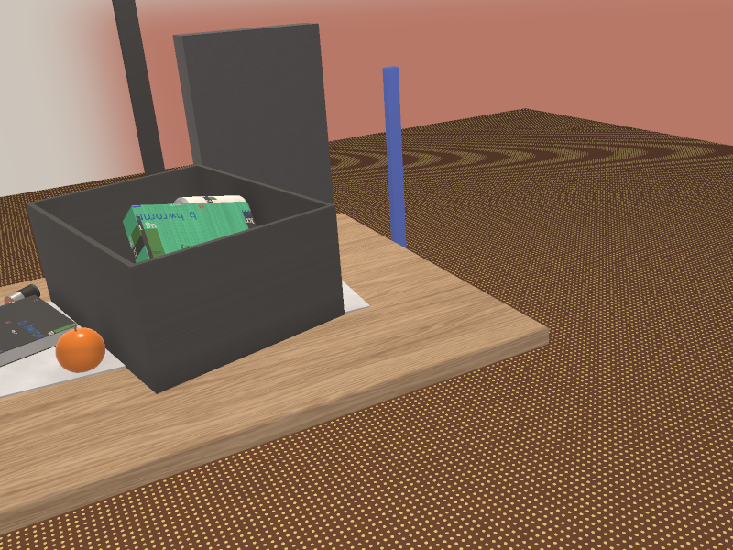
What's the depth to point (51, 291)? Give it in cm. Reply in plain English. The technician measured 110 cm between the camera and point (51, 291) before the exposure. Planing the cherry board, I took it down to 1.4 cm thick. I'll go with the given 110 cm.
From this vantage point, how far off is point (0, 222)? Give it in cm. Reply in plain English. 432.4 cm.
